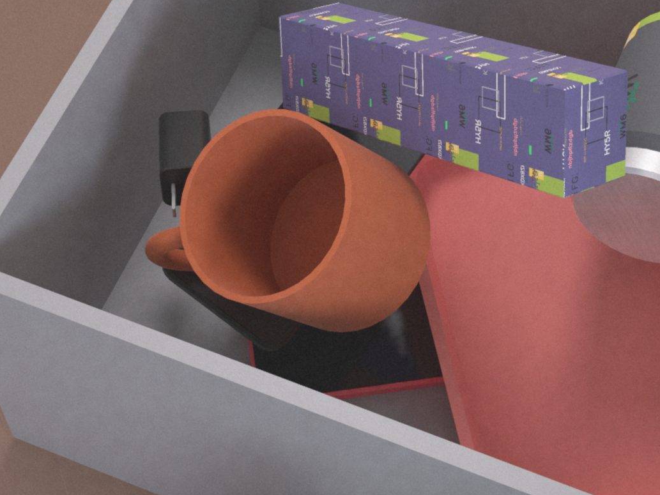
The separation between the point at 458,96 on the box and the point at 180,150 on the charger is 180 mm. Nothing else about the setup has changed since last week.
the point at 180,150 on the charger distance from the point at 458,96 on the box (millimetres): 180
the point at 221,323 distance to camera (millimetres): 1045
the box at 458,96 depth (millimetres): 846
